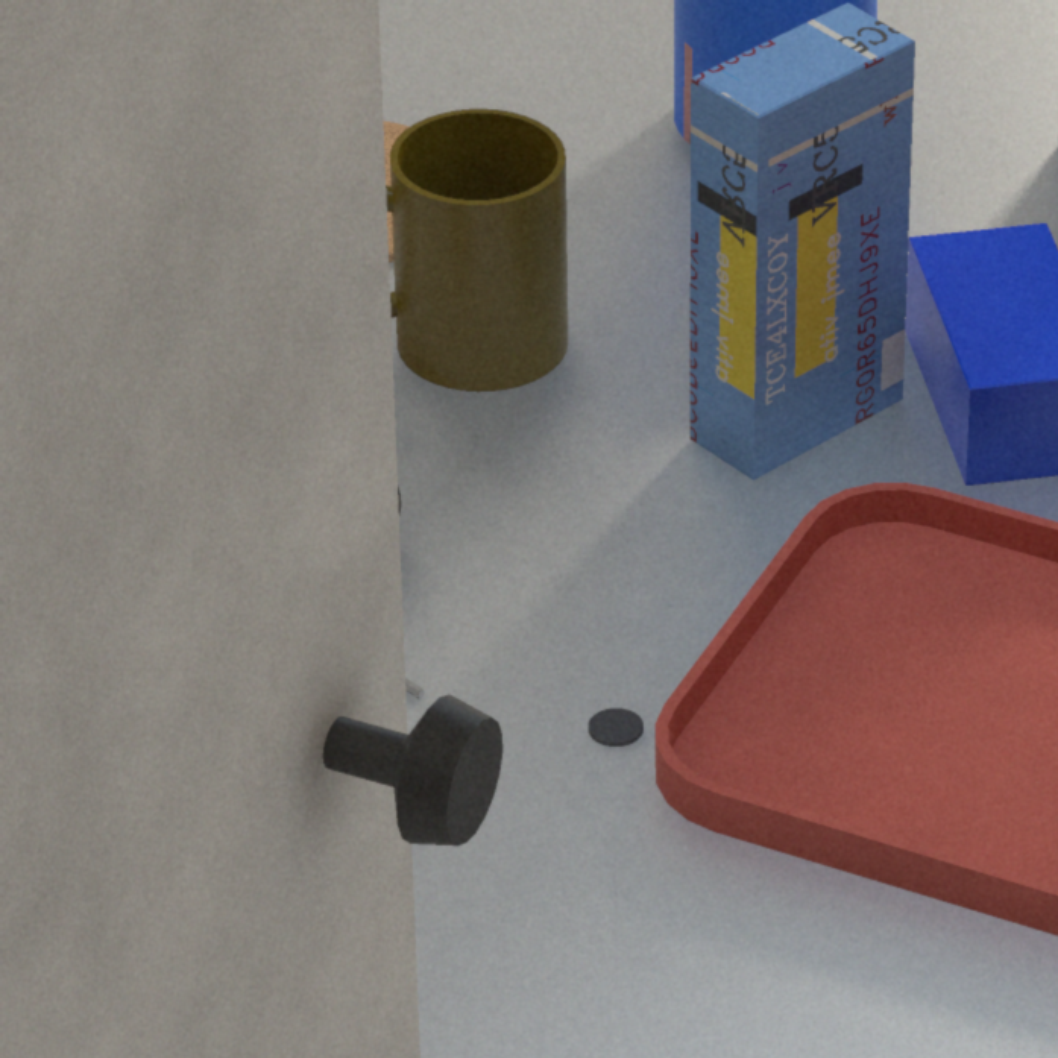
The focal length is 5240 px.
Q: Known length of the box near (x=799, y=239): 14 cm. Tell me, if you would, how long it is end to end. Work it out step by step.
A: Real size = 14.0 cm, as given
There's nothing to calculate: the length is 14.0 cm.
